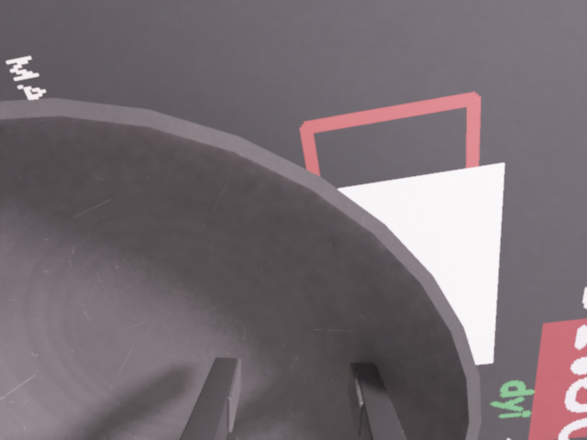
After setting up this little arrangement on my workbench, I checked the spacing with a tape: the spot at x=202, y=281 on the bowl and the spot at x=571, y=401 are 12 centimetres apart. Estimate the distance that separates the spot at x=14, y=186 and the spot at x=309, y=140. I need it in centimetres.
about 6.2 centimetres
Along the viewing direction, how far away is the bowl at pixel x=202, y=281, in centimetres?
about 10.1 centimetres
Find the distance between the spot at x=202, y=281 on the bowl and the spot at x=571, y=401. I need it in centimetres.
12 centimetres
